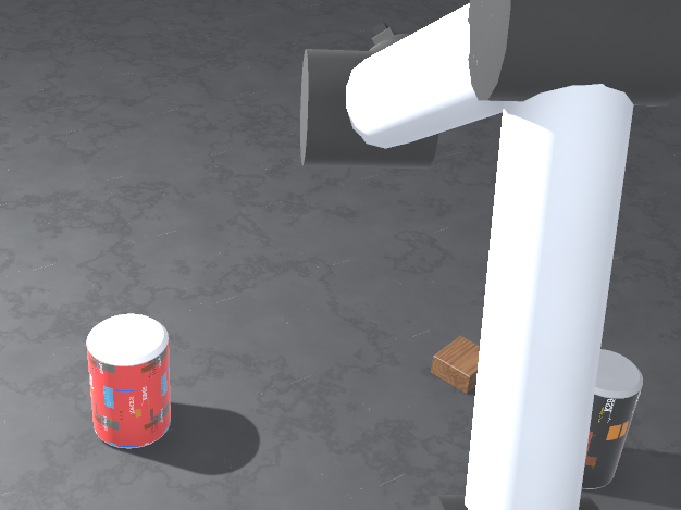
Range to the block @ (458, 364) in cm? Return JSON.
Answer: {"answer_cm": 102.2}
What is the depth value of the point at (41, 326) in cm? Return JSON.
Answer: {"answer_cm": 106.1}
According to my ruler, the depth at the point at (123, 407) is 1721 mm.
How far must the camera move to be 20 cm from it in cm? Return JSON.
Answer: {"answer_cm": 152.1}
